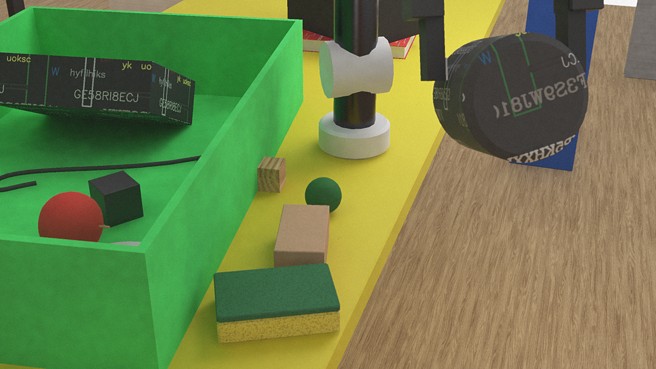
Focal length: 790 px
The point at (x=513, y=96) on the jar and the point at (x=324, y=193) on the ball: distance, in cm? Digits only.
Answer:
33.1
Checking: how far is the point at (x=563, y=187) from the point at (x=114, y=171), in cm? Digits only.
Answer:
214
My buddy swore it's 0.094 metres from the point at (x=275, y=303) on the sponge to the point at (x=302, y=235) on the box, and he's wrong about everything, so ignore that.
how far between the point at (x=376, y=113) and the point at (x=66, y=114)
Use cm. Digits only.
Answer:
40.6
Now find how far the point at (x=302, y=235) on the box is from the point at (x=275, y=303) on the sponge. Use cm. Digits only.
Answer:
9.9
